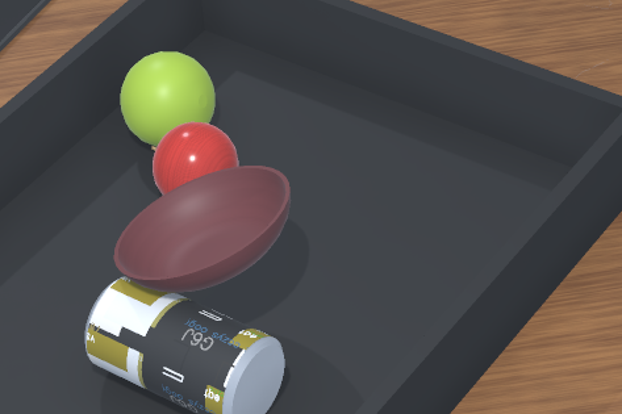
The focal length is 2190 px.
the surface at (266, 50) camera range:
5.7 feet.
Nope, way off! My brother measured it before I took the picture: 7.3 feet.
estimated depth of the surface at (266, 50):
7.3 feet.
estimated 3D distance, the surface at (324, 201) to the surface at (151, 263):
0.7 feet.
